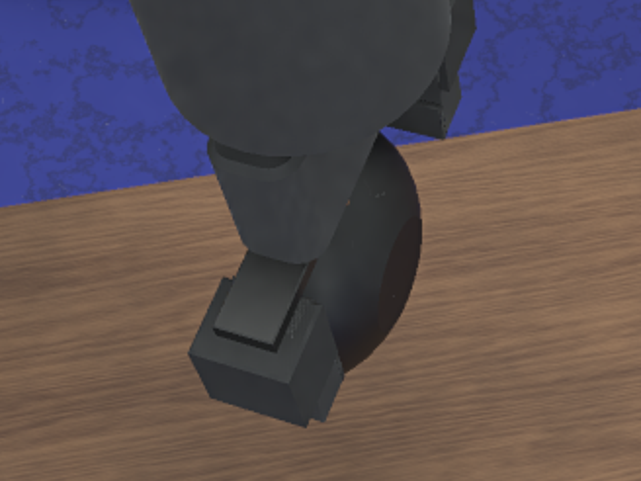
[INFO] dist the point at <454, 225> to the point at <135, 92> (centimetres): 126.3
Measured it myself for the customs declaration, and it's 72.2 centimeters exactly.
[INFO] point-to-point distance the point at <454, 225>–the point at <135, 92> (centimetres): 72.2
